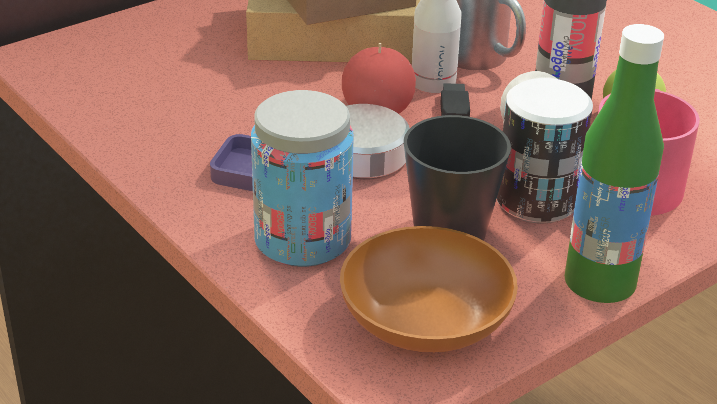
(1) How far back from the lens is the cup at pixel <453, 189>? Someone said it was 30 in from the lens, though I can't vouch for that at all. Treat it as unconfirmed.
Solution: About 40.1 in
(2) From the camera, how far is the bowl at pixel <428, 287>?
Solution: About 40.3 in
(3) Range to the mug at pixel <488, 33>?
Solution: About 51.3 in
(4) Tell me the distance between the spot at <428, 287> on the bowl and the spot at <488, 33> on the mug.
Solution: About 14.9 in
